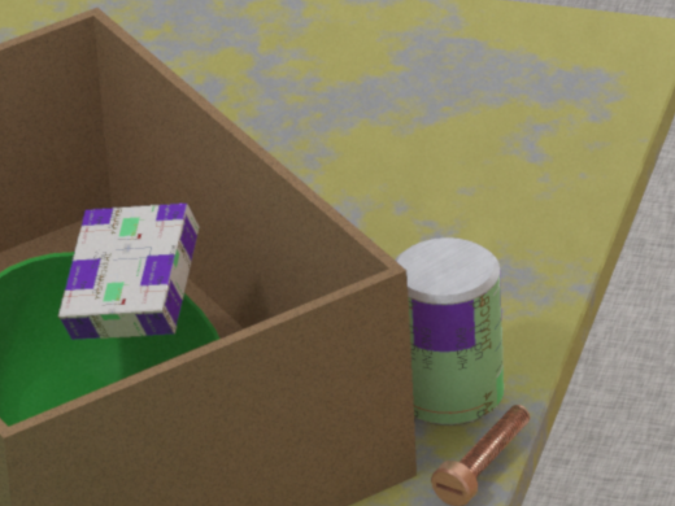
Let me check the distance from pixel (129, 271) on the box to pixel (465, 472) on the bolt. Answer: about 0.26 metres
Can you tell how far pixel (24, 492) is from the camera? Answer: about 2.84 metres
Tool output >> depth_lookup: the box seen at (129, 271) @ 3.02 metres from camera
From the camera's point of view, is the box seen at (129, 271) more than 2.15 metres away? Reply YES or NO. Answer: YES
